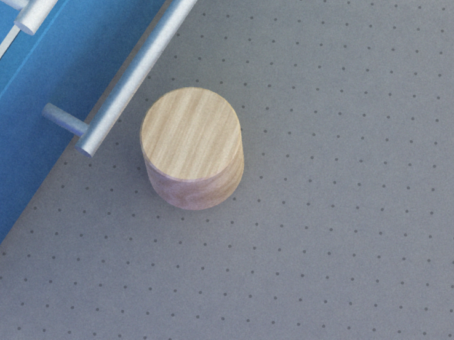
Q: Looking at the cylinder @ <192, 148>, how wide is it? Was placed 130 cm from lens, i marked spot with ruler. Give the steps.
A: Distance = 130.0 cm (from the question)
Edge pixels: (145, 160), (240, 136)
Apparent span = √((240 - 145)² + (160 - 136)²) = 98 px
Focal length ≈ 2000 px
Real span = distance × apparent span / focal length = 130.0 × 98 / 2000 = 6.4 cm
